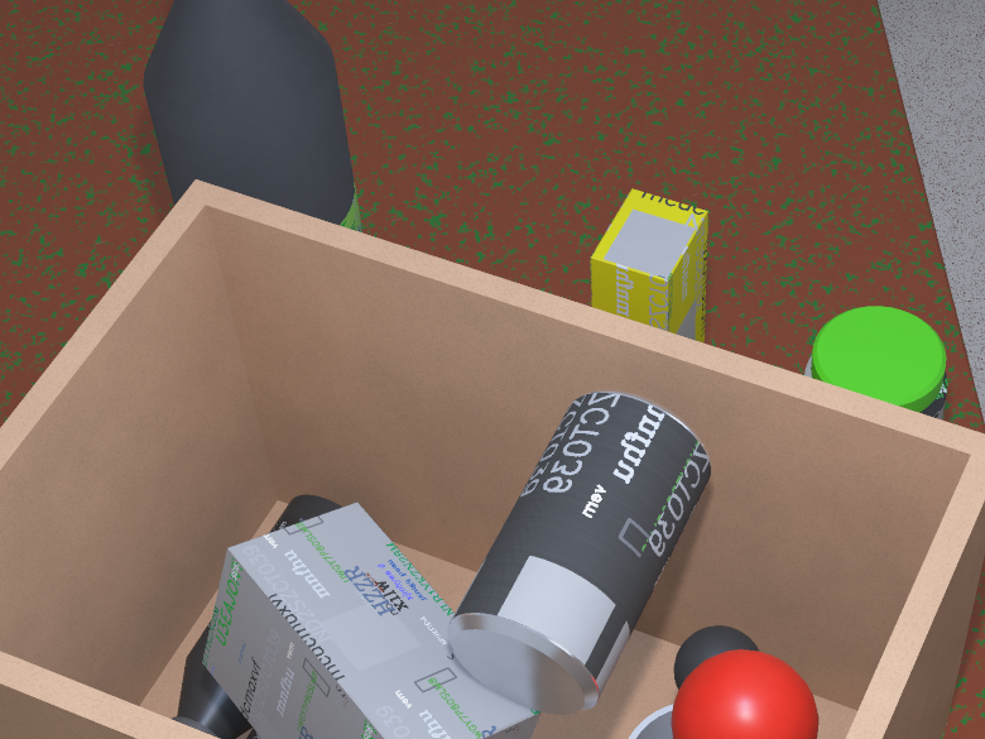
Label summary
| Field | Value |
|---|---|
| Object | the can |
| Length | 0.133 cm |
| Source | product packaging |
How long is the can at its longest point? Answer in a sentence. 0.133 cm can't be right. It looks like about 0.133 m.
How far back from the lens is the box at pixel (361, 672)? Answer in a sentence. The box at pixel (361, 672) sits about 0.836 m away.
